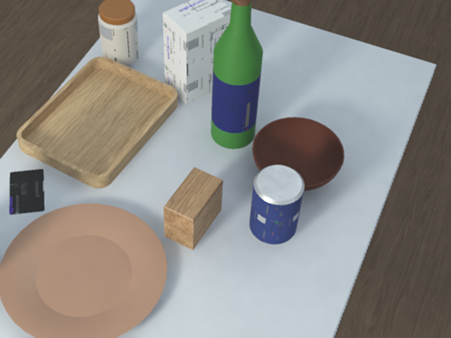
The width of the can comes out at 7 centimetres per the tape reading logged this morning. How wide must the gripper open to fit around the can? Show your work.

Real size ≈ 7.0 cm (from the question)
So the width is 7.0 cm.
